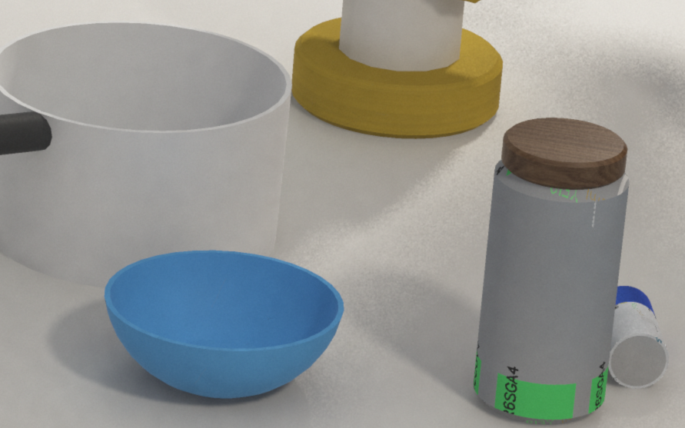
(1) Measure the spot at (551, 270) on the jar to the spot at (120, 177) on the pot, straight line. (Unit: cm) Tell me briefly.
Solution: About 27 centimeters.
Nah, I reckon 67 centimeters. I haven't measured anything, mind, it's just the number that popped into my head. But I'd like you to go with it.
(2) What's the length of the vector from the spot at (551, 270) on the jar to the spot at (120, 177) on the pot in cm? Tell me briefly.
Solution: About 27 centimeters.
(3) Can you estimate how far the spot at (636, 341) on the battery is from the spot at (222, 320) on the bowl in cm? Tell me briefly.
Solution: I'd say 22 centimeters.
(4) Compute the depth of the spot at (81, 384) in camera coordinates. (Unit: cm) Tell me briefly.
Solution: Around 207 centimeters.
